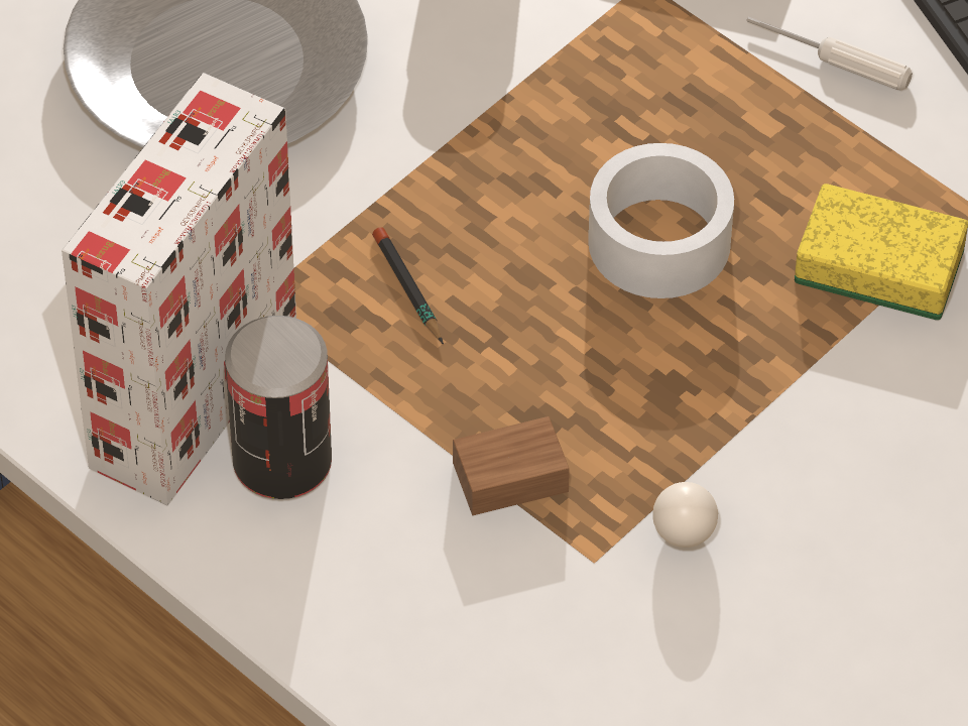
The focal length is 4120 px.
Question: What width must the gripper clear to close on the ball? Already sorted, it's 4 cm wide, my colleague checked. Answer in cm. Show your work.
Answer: Physical size = 4.0 cm (your figure)
Answer: 4.0 cm
